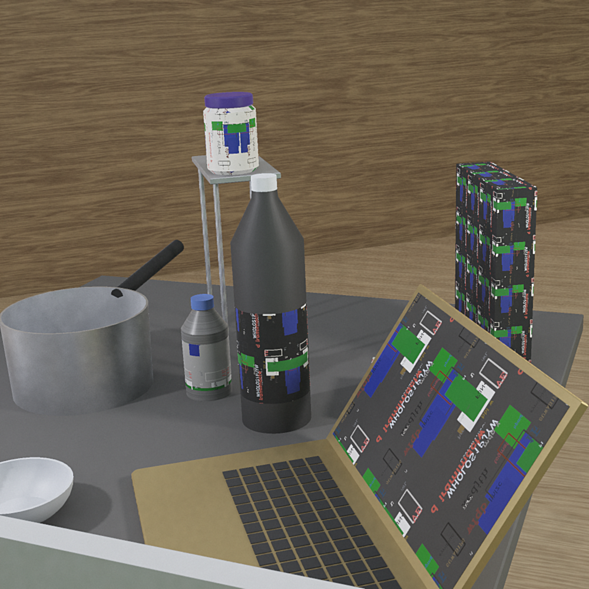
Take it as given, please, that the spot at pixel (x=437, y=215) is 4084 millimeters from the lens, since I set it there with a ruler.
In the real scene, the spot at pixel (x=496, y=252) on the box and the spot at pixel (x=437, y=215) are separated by 3133 millimeters, point to point.
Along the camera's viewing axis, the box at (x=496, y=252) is 993 millimeters out.
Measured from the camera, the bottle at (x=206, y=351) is 1016 millimeters away.
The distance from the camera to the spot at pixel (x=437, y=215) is 4084 millimeters.
